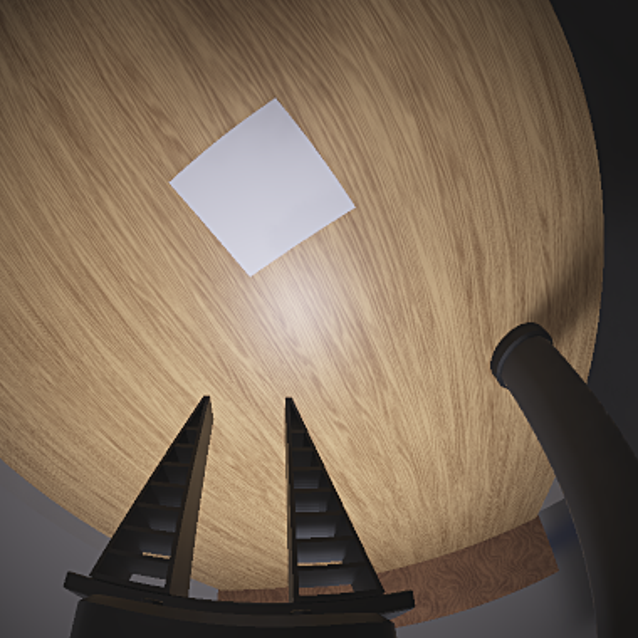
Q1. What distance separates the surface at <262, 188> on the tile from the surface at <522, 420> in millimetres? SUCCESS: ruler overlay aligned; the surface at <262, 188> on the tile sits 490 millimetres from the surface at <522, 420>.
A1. 490

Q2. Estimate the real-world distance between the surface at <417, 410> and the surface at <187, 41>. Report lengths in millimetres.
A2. 455

